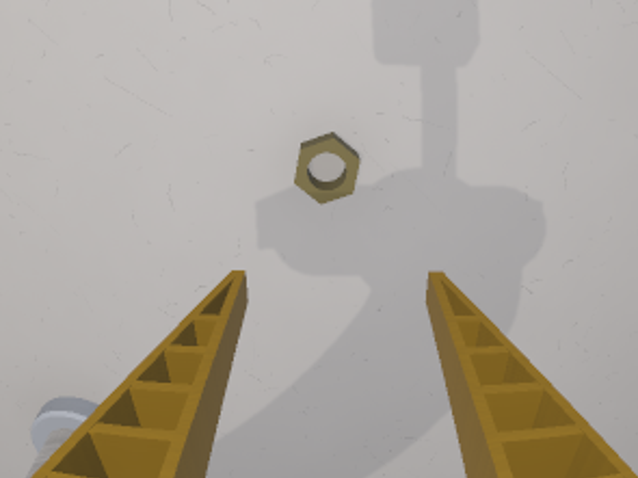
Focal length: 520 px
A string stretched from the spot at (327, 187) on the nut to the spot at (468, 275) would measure 10.7 cm.
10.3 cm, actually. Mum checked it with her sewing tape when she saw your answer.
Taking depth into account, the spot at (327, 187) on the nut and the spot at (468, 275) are 10.3 cm apart.
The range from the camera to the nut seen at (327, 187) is 26.8 cm.
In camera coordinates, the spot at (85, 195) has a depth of 28 cm.
